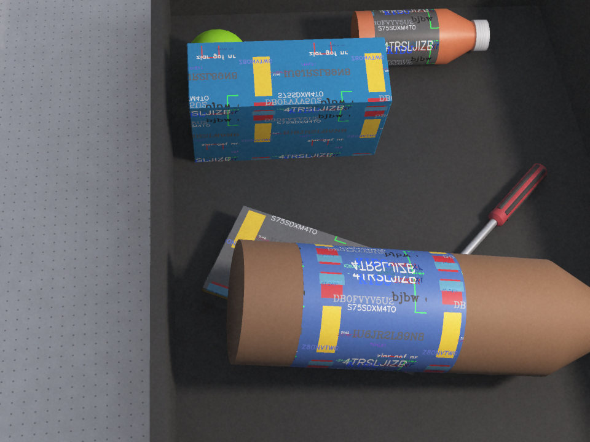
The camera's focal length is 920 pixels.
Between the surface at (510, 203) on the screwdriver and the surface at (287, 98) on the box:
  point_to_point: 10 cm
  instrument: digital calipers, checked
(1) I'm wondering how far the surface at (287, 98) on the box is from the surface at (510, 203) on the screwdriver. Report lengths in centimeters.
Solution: 10 cm
